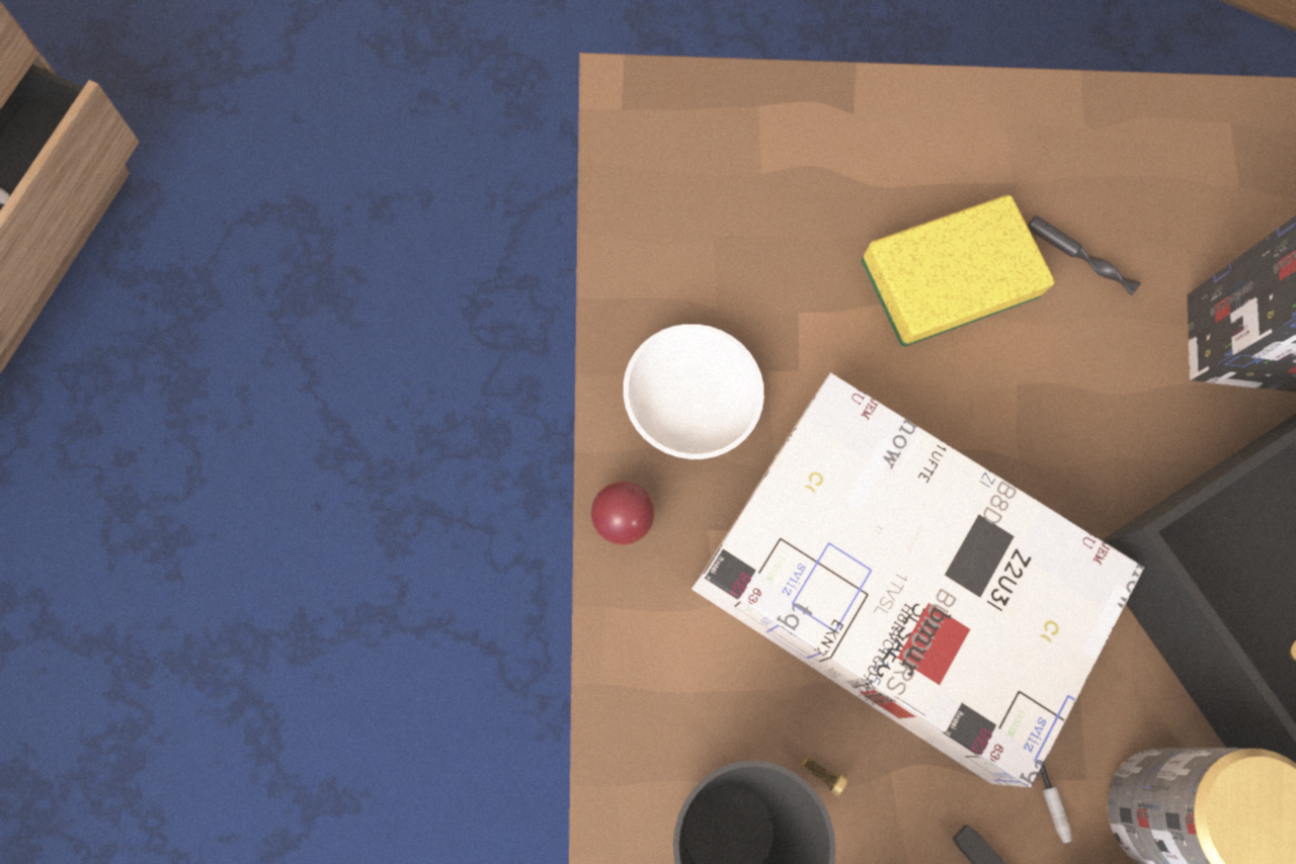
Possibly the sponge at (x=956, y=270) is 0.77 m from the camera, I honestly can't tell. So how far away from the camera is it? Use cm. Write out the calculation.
True size ≈ 11.2 cm
Edge pixels: (879, 297), (1034, 241)
Size in the image = √((1034 − 879)² + (297 − 241)²) = 165 px
Focal length ≈ 1140 px
Depth = focal length × true size ÷ size in the image = 1140 × 11.2 ÷ 165 = 77.4 cm
